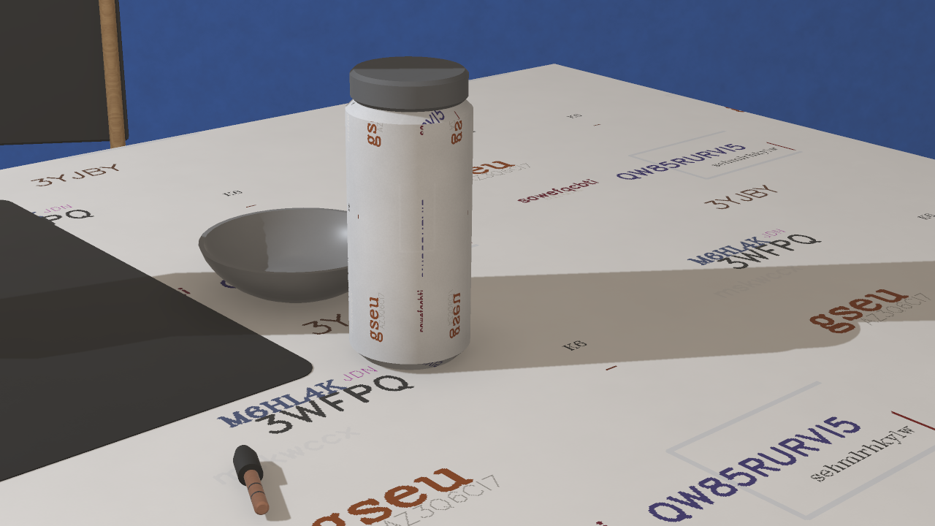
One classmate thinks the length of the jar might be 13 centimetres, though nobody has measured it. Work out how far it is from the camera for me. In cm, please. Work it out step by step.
True size ≈ 15.9 cm
Opposite edges: (409, 56), (409, 369)
Apparent size = 369 - 56 = 313 px
Focal length ≈ 1420 px
Depth = focal length * true size / apparent size = 1420 * 15.9 / 313 = 72.1 cm
